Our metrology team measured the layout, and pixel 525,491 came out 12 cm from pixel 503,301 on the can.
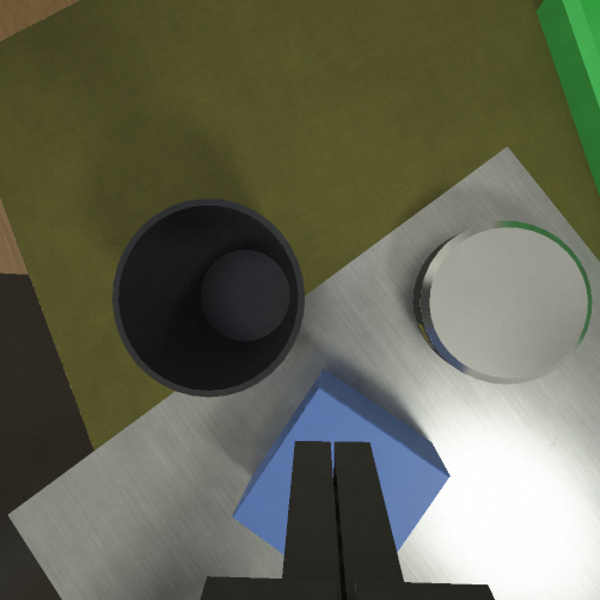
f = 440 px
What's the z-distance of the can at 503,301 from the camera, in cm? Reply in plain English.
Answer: The depth of the can at 503,301 is 23 cm.
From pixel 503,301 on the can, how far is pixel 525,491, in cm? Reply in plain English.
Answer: The segment joining pixel 503,301 on the can and pixel 525,491 has a length of 12 cm.
